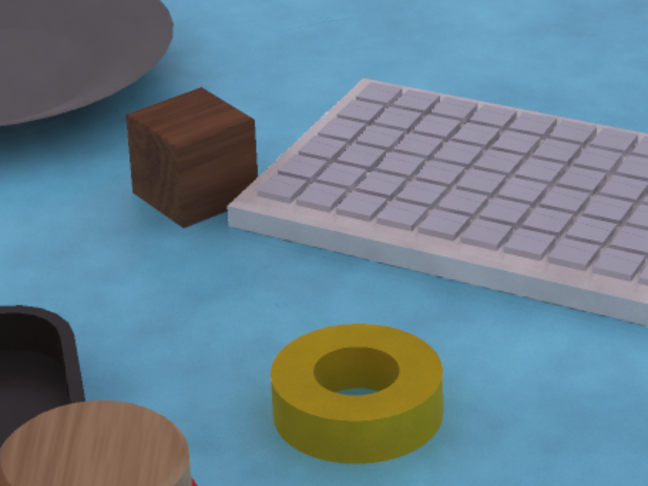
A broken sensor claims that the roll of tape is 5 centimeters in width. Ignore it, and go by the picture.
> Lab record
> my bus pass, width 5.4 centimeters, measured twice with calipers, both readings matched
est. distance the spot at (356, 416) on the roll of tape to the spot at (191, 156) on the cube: 19 centimeters
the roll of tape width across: 6 centimeters
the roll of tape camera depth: 80 centimeters
